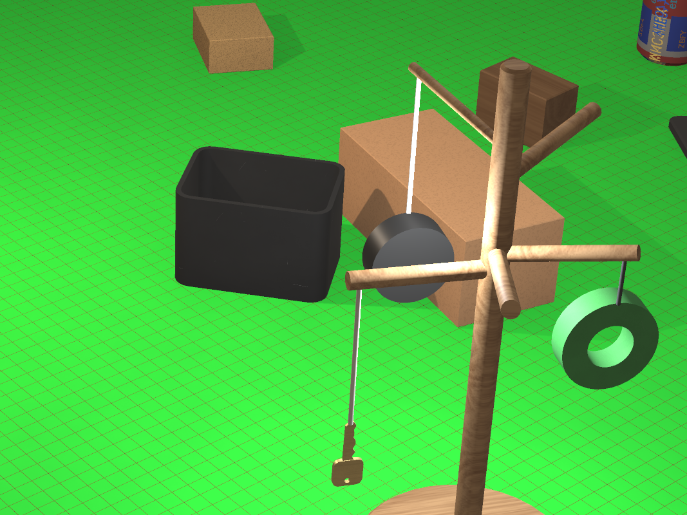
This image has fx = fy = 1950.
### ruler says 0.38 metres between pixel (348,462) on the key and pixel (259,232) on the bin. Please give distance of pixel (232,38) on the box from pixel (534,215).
about 0.5 metres

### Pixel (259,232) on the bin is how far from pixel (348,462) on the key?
0.38 metres

